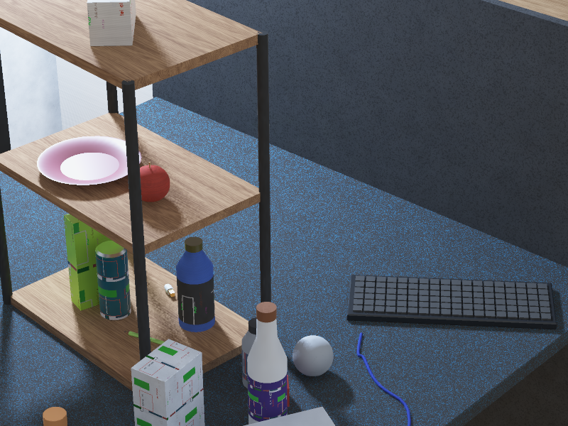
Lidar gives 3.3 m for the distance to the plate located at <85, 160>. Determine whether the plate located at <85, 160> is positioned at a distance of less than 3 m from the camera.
No

